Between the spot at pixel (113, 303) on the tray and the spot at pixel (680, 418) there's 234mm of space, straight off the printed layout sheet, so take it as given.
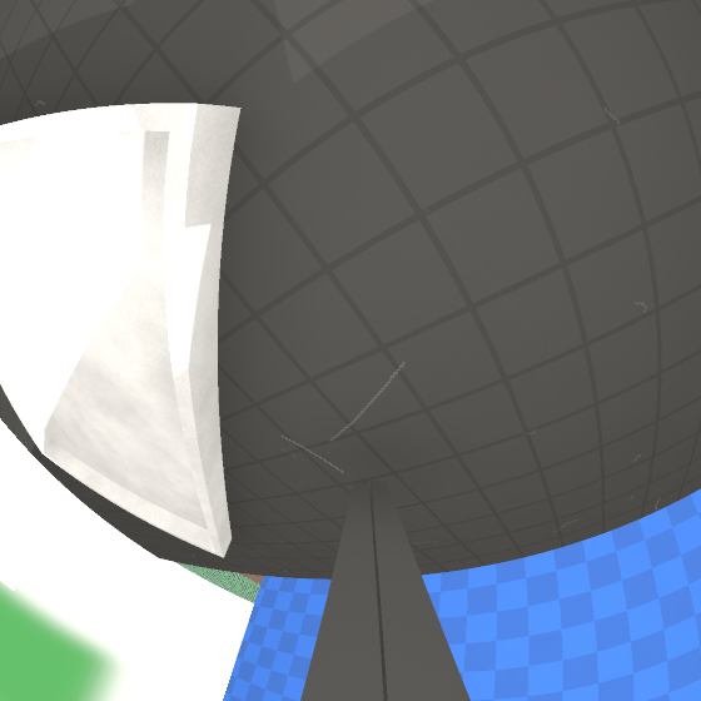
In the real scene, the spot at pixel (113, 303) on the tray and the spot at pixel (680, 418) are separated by 234mm, point to point.
